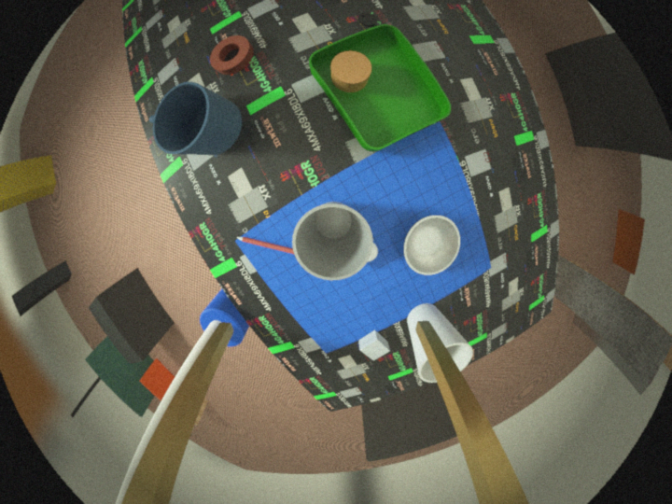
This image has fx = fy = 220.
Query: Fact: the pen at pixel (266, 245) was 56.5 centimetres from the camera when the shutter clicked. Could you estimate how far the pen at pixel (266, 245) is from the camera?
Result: 56.5 centimetres
